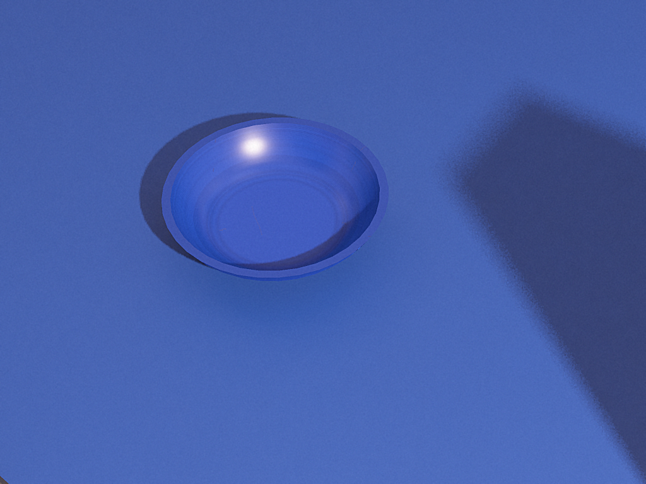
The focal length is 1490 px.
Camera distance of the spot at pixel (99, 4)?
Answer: 24 in
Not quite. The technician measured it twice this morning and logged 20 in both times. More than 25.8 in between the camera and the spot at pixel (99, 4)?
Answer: Nope
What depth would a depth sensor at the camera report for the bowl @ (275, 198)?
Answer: 17.2 in
